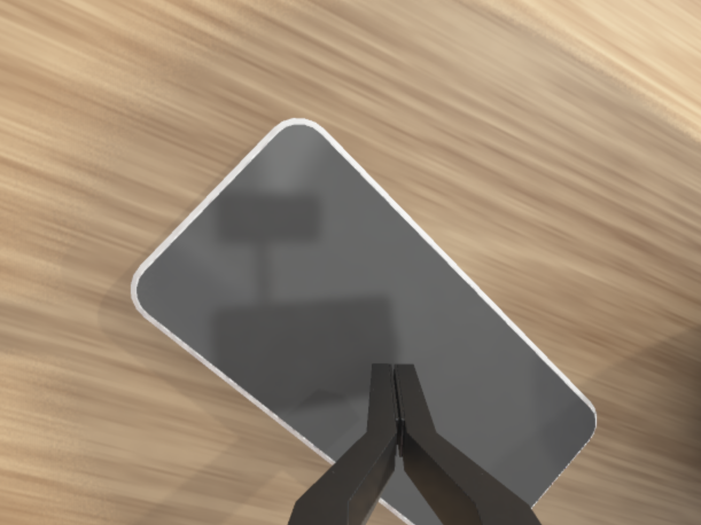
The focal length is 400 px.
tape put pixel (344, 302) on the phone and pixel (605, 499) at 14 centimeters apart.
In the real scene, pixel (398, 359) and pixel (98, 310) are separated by 9 centimeters, point to point.
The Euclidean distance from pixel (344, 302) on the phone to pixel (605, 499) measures 14 centimeters.
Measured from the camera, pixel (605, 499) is 16 centimeters away.
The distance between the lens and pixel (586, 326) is 15 centimeters.
